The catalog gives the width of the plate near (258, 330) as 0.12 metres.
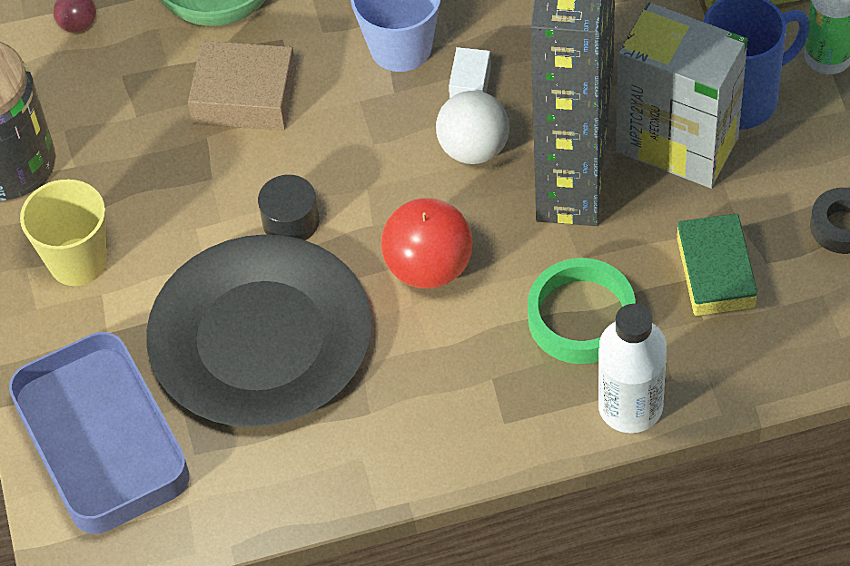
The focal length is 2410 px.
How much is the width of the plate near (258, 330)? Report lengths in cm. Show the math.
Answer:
Physical size: about 12.0 cm (your figure)
No estimate is needed, so the answer is 12.0 cm.
